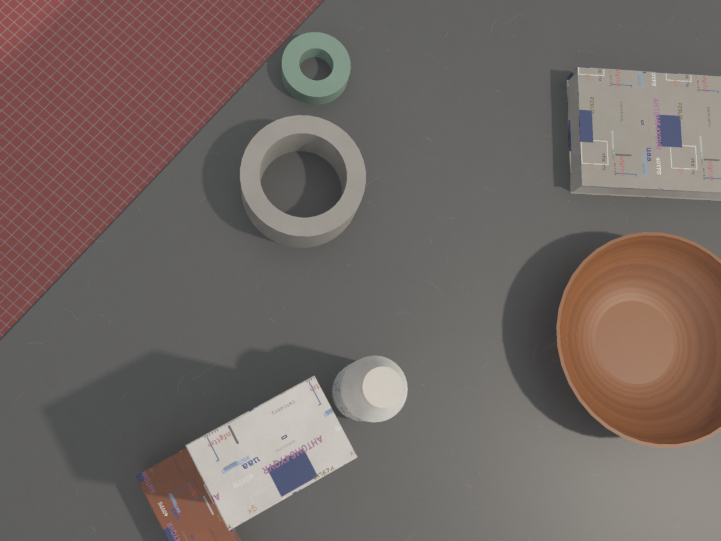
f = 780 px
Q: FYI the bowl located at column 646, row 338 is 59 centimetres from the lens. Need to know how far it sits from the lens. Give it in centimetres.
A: 59 centimetres
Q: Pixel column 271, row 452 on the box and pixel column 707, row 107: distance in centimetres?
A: about 43.3 centimetres
